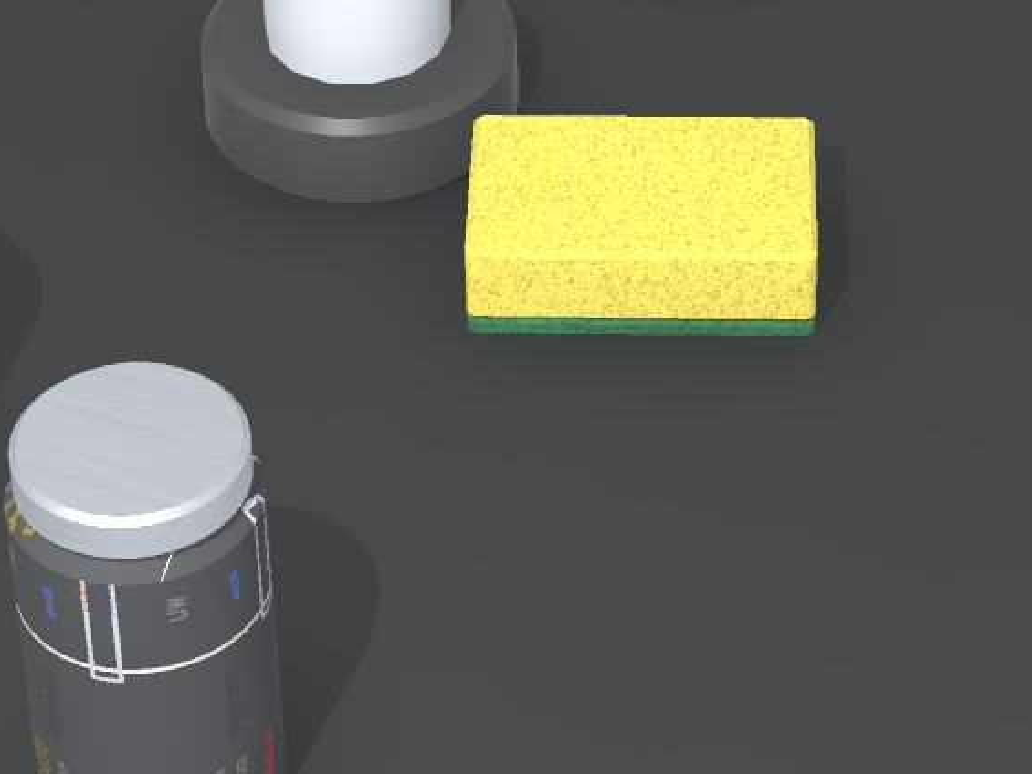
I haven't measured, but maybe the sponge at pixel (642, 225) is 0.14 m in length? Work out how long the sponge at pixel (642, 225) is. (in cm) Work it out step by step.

Depth ≈ 133.2 cm
Endpoints: (466, 224), (815, 227)
Size in pixels = √((815 - 466)² + (227 - 224)²) = 349 px
Focal length ≈ 4290 px
Real size = depth × size in pixels / focal length = 133.2 × 349 / 4290 = 10.8 cm
